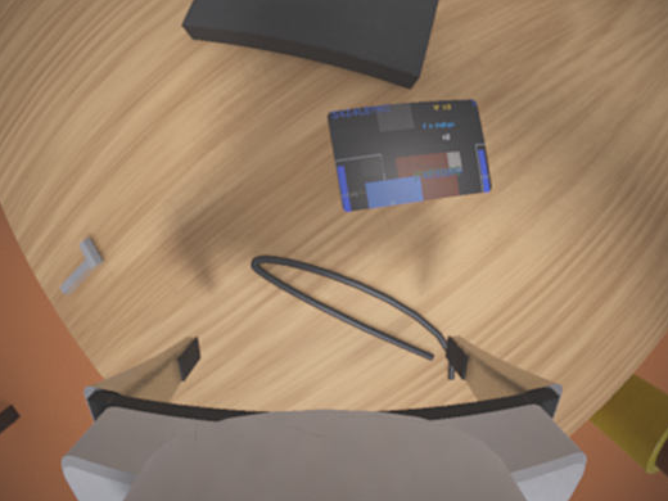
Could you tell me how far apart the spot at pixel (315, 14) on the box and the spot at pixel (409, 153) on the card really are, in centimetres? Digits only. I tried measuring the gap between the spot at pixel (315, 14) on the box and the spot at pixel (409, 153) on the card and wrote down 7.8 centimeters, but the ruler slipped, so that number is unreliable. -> 8.8
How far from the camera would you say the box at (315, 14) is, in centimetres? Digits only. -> 14
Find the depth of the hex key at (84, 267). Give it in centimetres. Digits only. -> 16.4
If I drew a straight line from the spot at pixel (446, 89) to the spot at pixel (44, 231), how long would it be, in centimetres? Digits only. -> 26.9
